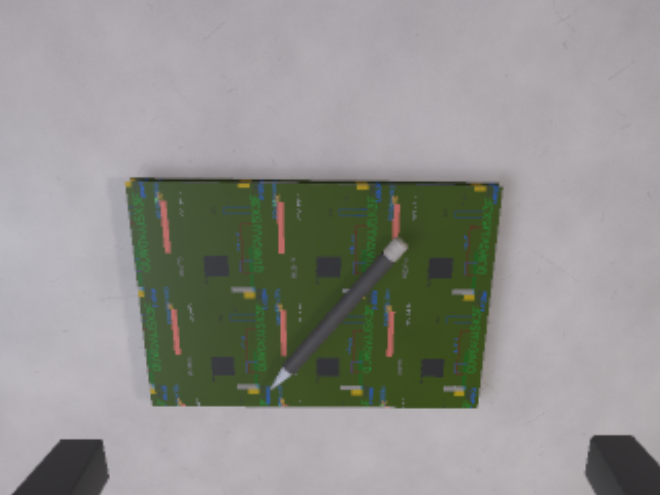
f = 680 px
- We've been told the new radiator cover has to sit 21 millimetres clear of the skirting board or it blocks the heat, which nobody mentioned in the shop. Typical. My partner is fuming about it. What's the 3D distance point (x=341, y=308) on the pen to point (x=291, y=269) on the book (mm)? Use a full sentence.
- A string stretched from point (x=341, y=308) on the pen to point (x=291, y=269) on the book would measure 34 millimeters.
